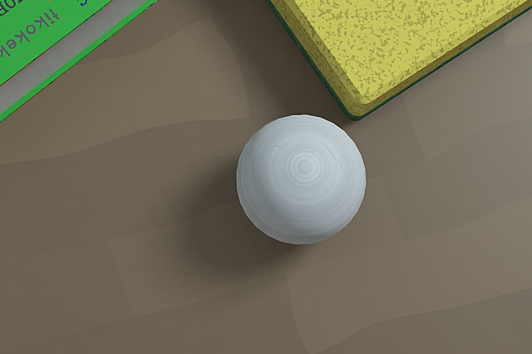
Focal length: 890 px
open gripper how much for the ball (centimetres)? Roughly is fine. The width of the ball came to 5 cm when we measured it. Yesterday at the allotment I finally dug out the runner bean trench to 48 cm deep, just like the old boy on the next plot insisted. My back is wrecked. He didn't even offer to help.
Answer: 5
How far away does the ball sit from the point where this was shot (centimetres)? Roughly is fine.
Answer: 33
